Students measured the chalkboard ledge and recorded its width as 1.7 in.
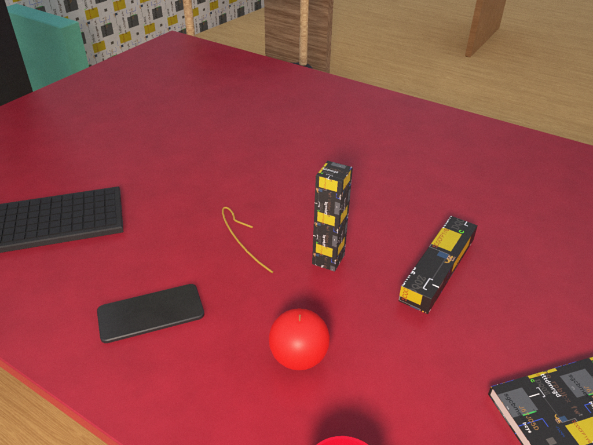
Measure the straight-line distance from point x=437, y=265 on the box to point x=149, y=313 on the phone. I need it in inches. It comes to 17.9 in.
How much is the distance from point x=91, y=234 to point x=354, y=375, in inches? Straight line: 20.5 in.
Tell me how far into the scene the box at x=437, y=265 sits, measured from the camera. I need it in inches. It's roughly 34.8 in from the lens.
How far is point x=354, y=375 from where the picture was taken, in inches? It's roughly 30 in from the lens.
